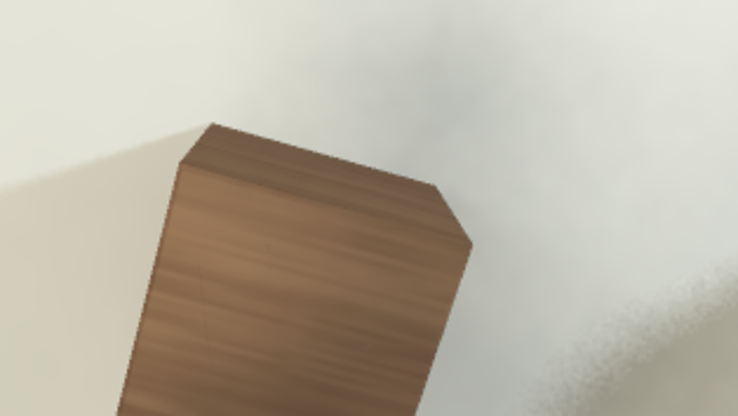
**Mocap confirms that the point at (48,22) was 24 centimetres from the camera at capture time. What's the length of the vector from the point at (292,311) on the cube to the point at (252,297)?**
0.9 centimetres.

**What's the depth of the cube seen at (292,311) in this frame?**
19.5 centimetres.

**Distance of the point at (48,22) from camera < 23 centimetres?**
No.

